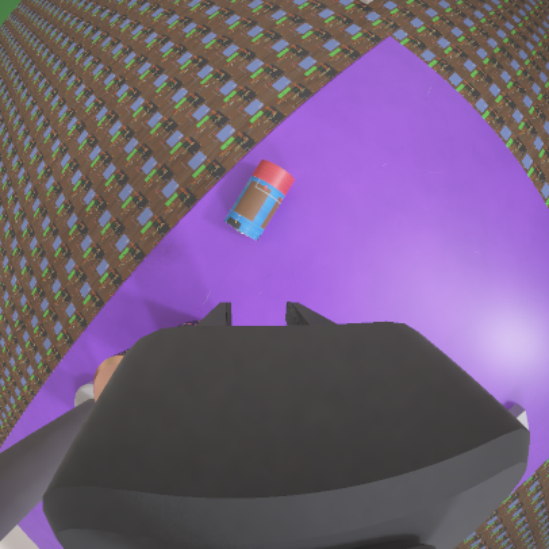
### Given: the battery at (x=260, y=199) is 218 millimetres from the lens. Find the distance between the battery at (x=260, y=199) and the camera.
No need to estimate: it's 218 millimetres.

